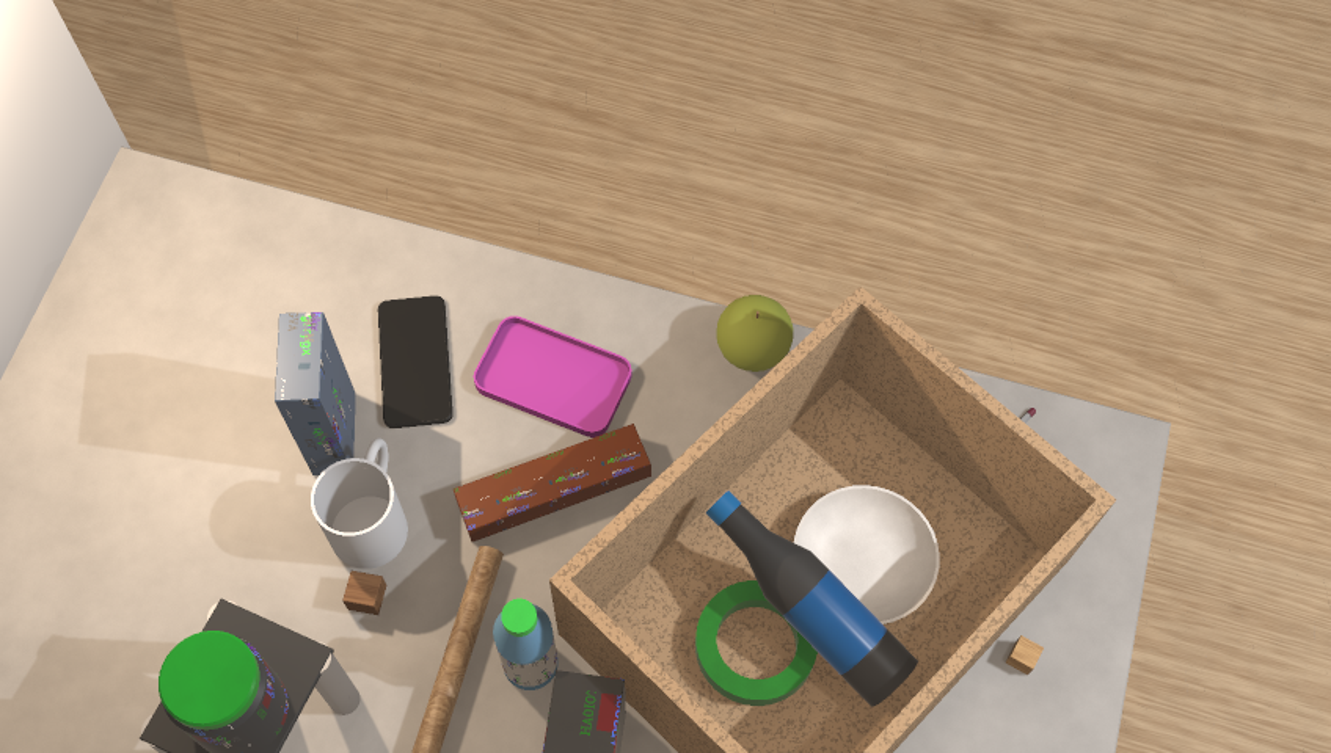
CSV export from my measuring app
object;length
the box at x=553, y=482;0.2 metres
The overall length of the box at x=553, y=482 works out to 0.2 metres.
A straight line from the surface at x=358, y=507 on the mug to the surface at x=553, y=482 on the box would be 0.2 metres long.
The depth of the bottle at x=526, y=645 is 1.5 metres.
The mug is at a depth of 1.7 metres.
